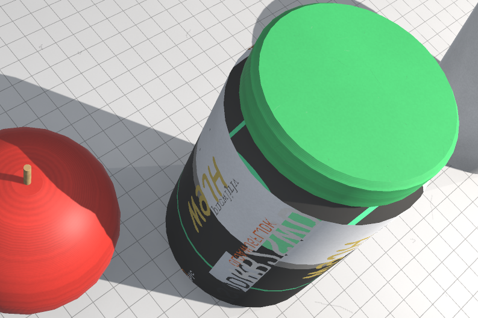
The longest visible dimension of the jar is 5.2 inches.
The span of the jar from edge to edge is 2.7 inches.
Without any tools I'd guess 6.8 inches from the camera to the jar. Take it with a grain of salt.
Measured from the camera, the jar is 6.9 inches away.
